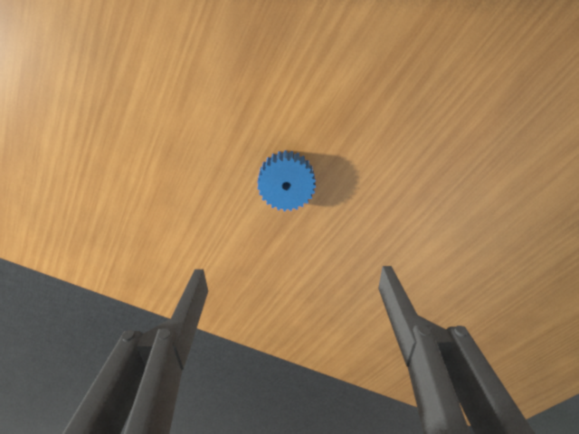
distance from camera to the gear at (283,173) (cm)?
25.7 cm

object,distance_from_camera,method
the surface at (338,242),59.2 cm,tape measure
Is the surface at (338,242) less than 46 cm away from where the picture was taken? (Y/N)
N

